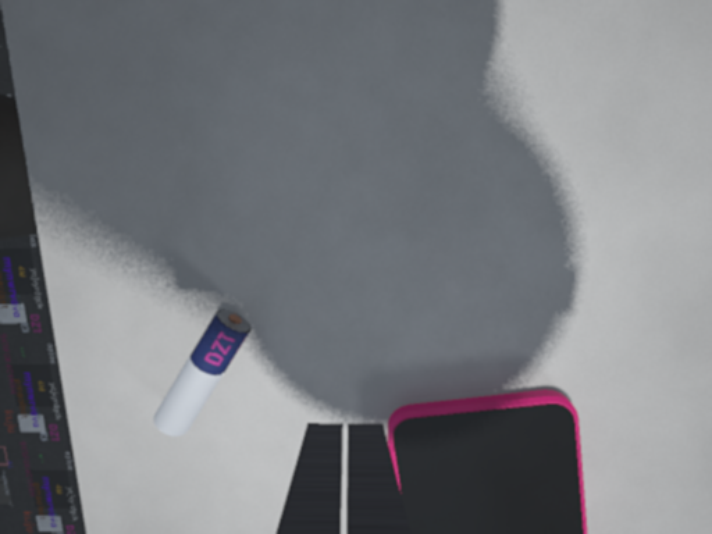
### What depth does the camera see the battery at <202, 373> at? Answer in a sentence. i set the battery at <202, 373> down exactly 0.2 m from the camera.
The distance from the camera to the battery at <202, 373> is 0.2 m.

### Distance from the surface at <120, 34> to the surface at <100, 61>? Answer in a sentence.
Between the surface at <100, 61> and the surface at <120, 34>, the distance is 0.016 m.

